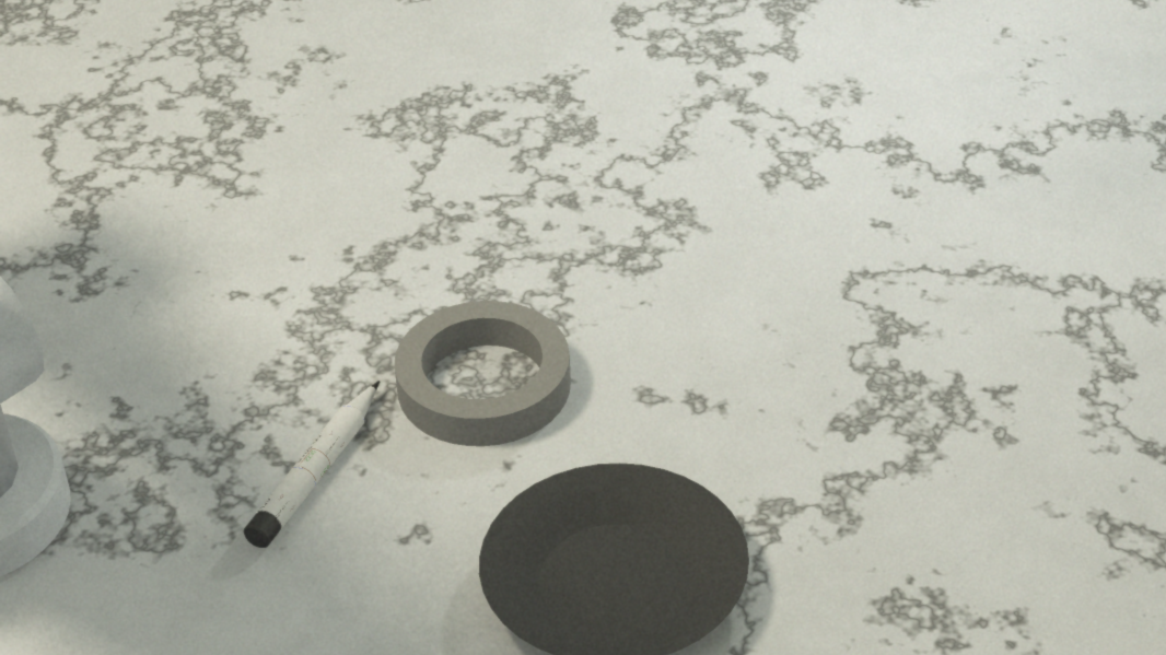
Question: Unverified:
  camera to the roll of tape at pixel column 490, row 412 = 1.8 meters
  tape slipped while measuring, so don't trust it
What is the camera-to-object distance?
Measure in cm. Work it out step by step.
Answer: Actual size ~ 10.7 cm
Edges: (396, 378), (568, 368)
Size in pixels = sqrt((568 - 396)**2 + (378 - 368)**2) = 172 px
Focal length ~ 2180 px
Depth = focal length * actual size / size in pixels = 2180 * 10.7 / 172 = 135.6 cm
